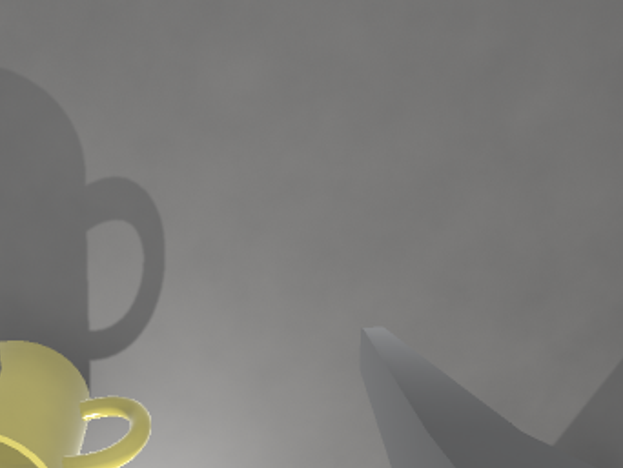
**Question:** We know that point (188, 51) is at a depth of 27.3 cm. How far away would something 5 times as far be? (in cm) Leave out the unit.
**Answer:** 136.5

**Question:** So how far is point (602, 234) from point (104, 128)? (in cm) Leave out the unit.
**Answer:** 26.9

